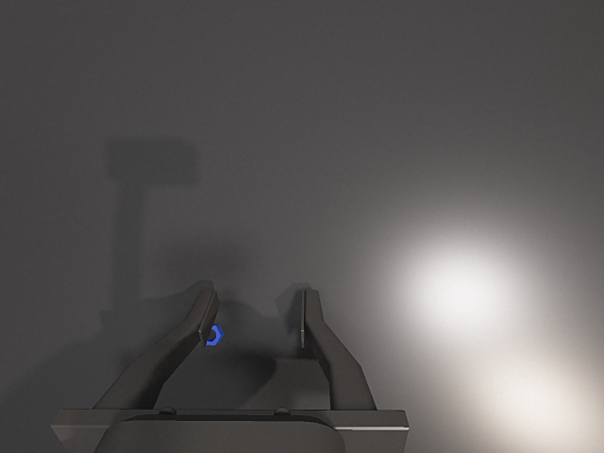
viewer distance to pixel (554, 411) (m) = 0.145
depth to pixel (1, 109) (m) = 0.21
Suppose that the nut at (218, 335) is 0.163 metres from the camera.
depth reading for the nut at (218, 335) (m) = 0.163
